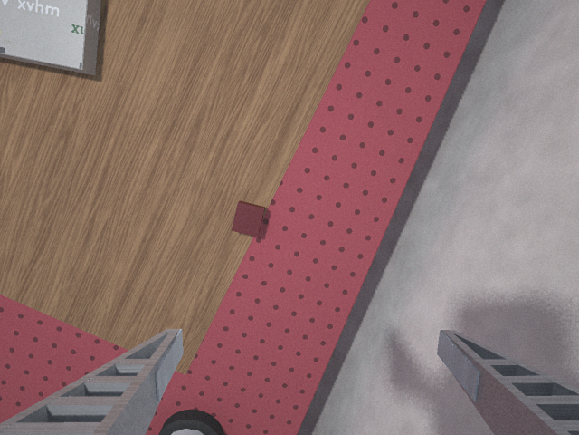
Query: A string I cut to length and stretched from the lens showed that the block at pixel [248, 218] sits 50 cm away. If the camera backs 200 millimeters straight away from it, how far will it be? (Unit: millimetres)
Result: 700 millimeters
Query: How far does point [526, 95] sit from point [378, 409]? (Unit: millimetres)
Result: around 492 millimeters
